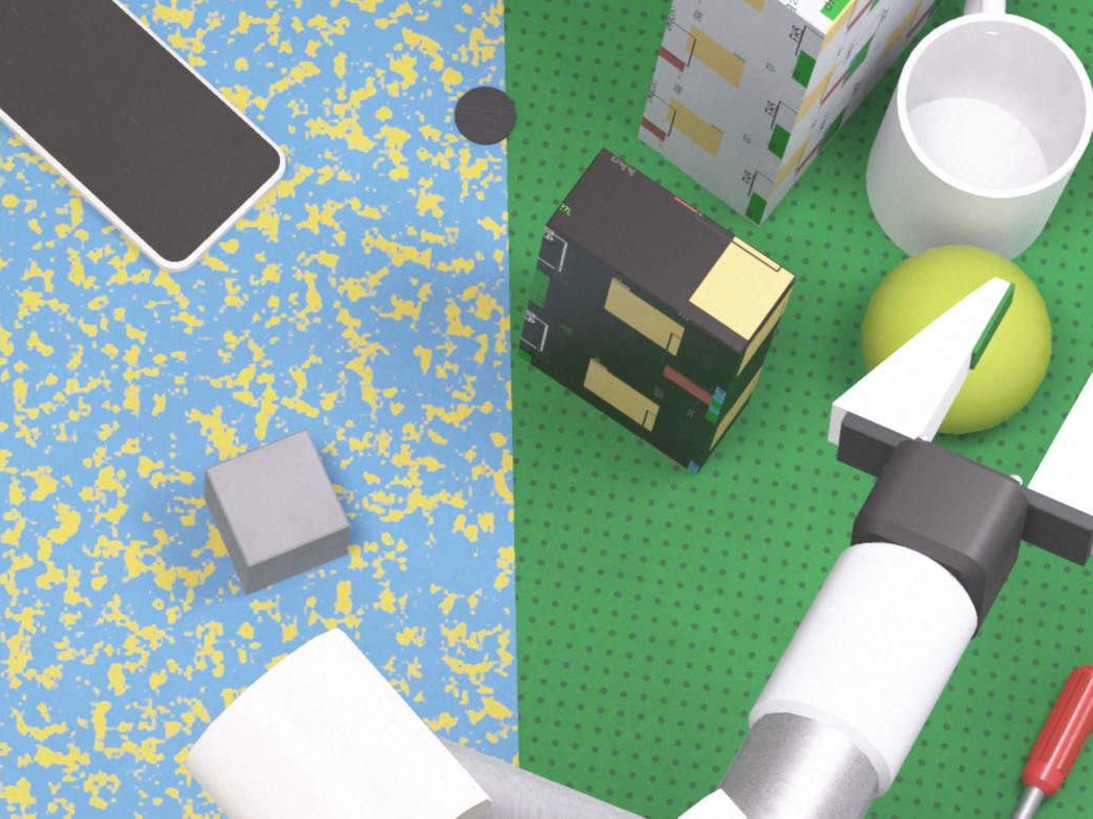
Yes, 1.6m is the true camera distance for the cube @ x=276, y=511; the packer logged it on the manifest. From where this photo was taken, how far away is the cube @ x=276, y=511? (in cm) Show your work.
Depth ≈ 160.0 cm, as given
No estimate is needed, so the answer is 160.0 cm.
